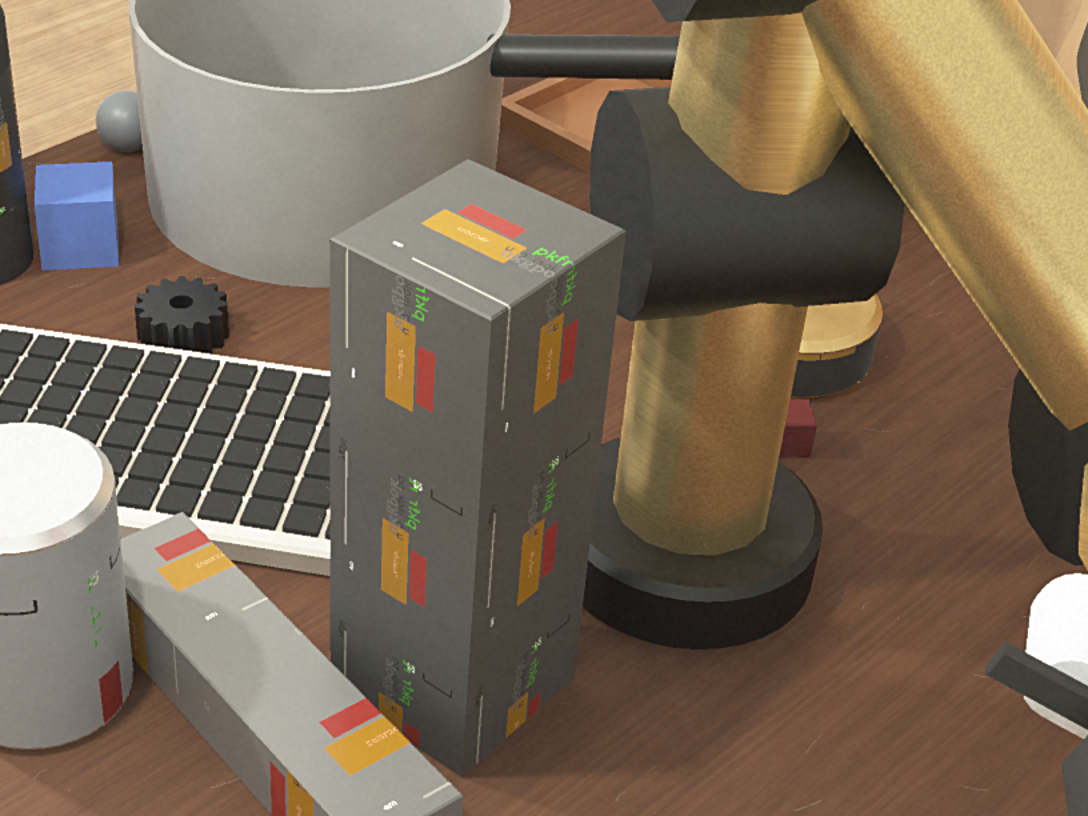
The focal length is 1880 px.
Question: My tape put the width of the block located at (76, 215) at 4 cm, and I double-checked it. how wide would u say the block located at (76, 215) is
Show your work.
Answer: Actual size ≈ 4.0 cm, as given
Answer: 4.0 cm
